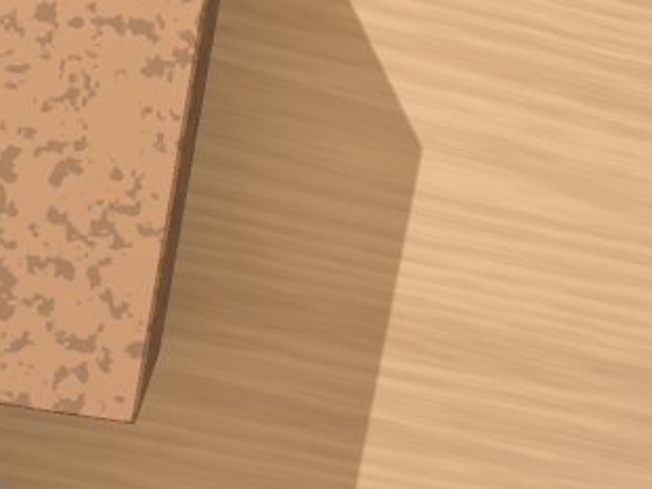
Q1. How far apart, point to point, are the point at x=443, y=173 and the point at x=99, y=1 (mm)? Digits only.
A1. 93

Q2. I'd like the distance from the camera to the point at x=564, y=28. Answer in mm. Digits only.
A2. 211

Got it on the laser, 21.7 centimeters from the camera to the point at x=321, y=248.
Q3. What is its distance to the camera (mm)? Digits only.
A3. 217

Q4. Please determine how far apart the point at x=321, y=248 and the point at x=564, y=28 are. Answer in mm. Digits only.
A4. 78

